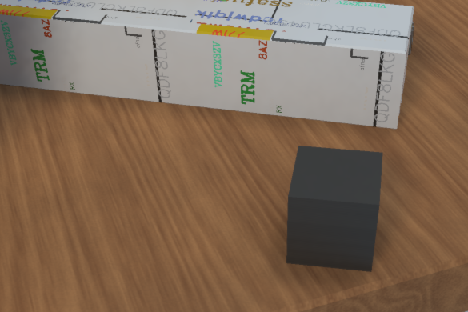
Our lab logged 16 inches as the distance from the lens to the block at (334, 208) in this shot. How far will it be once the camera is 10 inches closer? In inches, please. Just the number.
6
